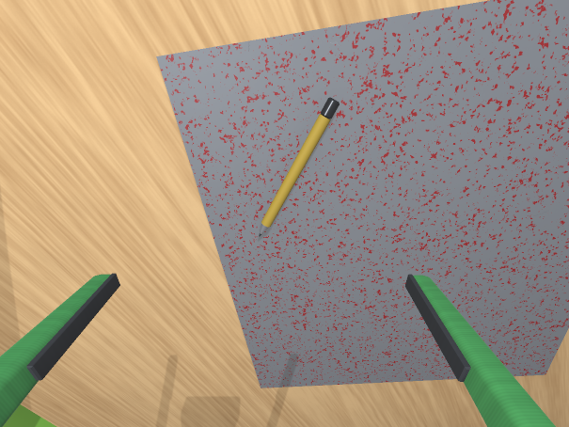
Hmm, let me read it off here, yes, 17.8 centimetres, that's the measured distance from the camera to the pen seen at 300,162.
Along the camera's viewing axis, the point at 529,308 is 23.8 centimetres out.
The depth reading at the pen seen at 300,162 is 17.8 centimetres.
